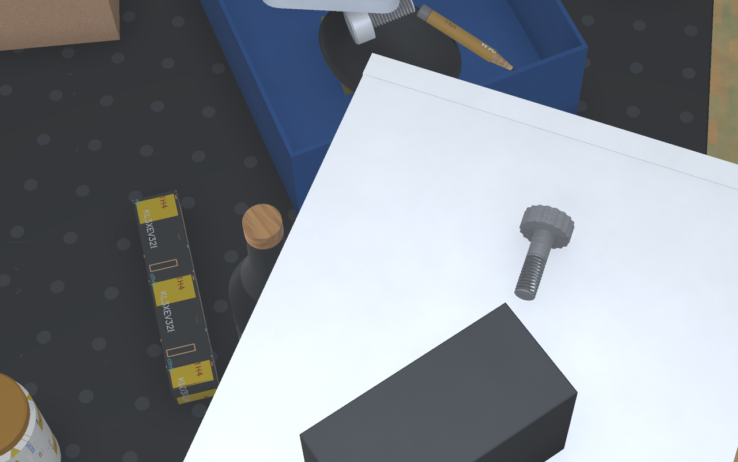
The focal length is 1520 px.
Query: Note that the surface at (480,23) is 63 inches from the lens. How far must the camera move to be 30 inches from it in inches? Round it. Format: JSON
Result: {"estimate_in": 33}
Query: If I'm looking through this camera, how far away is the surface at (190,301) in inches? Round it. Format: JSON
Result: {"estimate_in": 56}
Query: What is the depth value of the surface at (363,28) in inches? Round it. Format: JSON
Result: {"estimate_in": 59}
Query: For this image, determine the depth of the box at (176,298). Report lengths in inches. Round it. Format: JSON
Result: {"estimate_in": 56}
